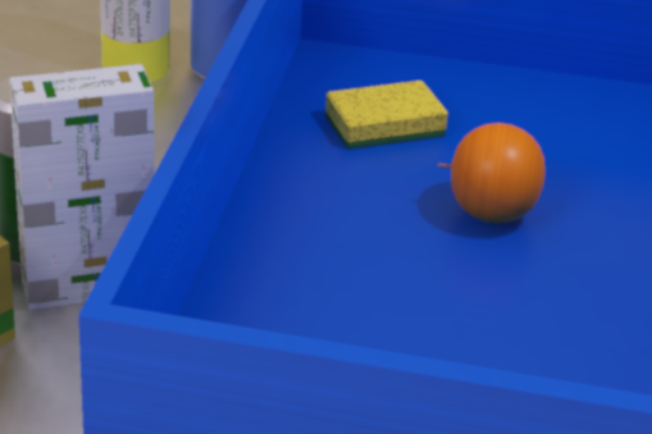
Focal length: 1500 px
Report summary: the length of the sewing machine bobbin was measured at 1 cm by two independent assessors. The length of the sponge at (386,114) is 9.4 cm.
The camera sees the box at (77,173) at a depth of 99.4 cm.
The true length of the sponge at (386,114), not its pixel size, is 9.4 cm.
